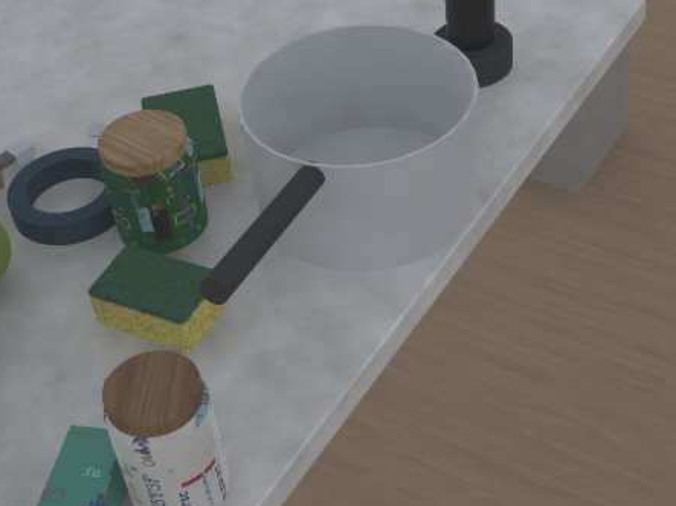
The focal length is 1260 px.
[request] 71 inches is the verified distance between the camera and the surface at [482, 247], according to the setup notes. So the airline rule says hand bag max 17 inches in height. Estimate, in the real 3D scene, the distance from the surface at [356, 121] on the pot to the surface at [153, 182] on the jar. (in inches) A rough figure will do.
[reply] 7 inches
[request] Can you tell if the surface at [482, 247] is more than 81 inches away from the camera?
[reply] no
